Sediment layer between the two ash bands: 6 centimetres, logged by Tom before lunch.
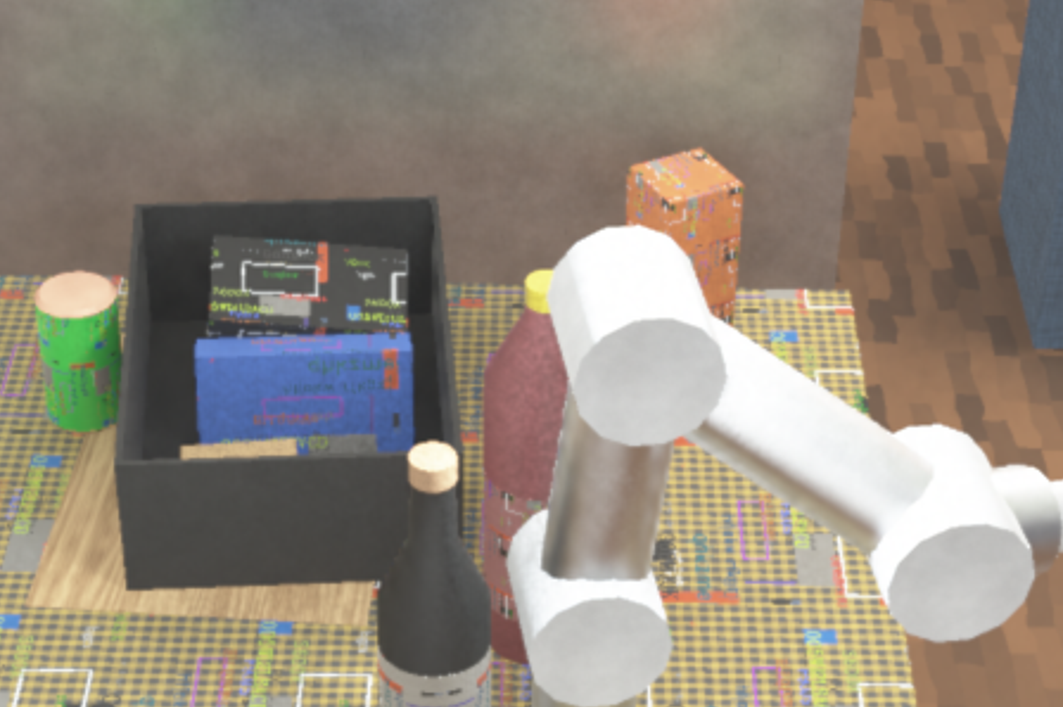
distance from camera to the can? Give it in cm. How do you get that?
Physical span ≈ 13.4 cm
Edges: (73, 273), (88, 433)
Apparent span = √((88 - 73)² + (433 - 273)²) = 161 px
Focal length ≈ 2620 px
Distance = focal length · physical span / apparent span = 2620 · 13.4 / 161 = 218.1 cm
